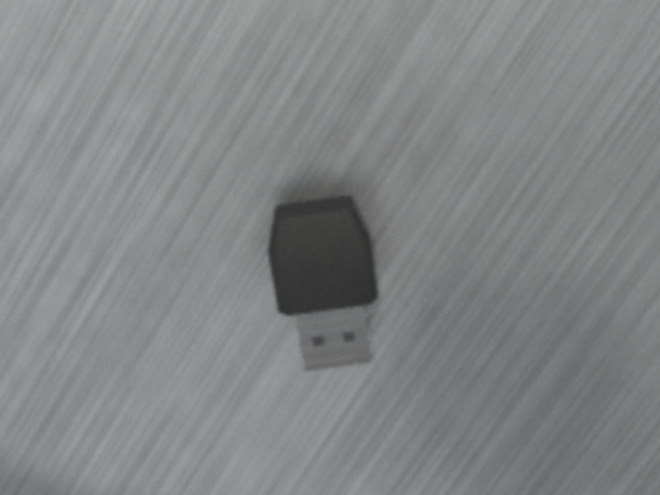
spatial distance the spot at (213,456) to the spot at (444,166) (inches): 2.7
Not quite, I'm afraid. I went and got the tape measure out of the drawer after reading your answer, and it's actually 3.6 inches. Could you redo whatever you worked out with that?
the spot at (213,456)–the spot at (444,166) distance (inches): 3.6
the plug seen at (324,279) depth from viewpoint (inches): 11.2
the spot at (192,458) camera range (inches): 12.4
